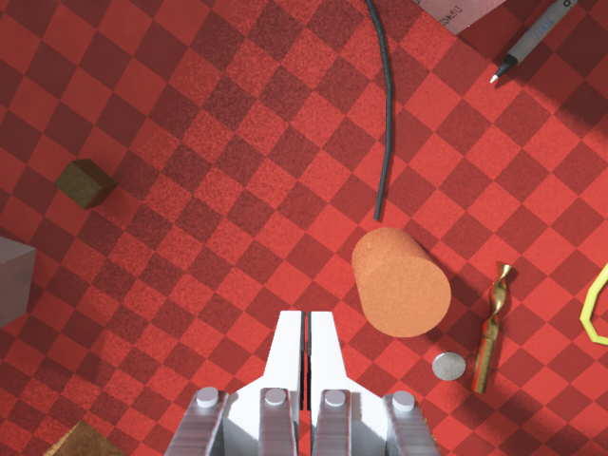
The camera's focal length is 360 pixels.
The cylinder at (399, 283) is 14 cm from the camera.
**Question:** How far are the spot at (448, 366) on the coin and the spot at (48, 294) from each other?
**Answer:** 21.8 cm.

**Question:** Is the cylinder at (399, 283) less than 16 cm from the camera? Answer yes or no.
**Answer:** Yes.

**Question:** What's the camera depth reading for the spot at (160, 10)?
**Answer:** 15.7 cm.

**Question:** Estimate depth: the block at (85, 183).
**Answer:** 16.2 cm.

